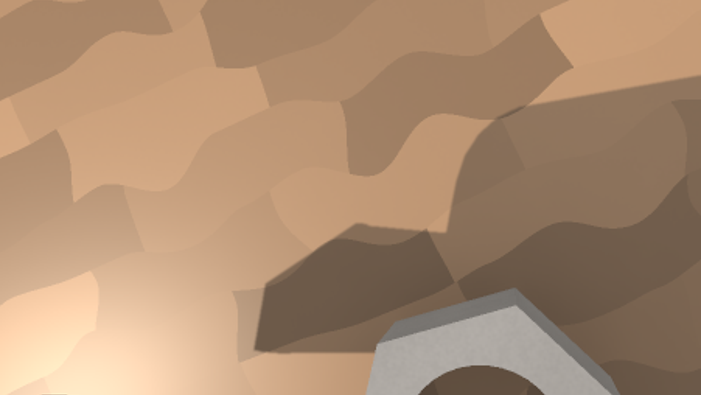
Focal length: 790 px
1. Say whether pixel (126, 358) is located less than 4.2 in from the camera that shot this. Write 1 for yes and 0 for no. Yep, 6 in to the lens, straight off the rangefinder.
0
